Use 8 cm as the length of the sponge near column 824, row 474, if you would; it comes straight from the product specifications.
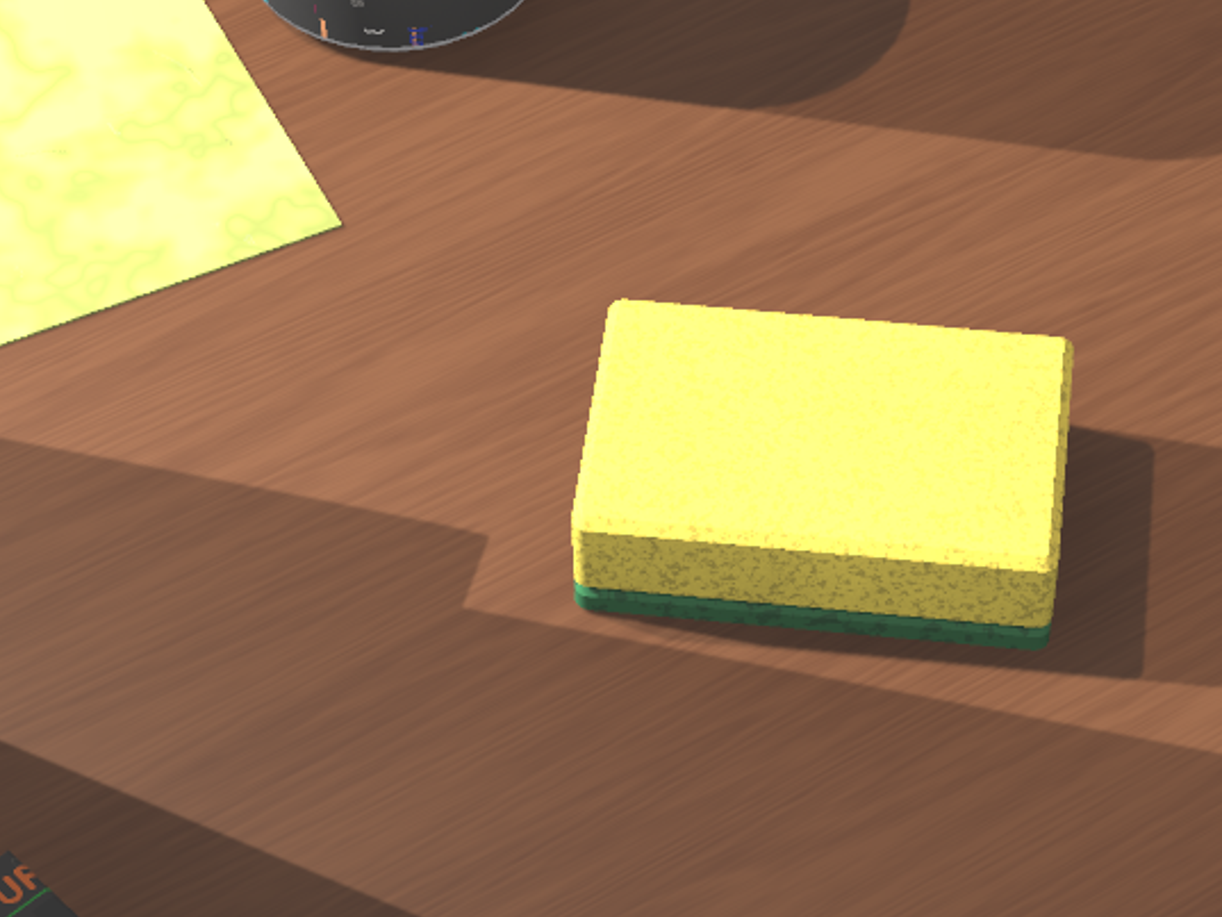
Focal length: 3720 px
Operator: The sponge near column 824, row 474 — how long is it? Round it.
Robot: 8 cm.
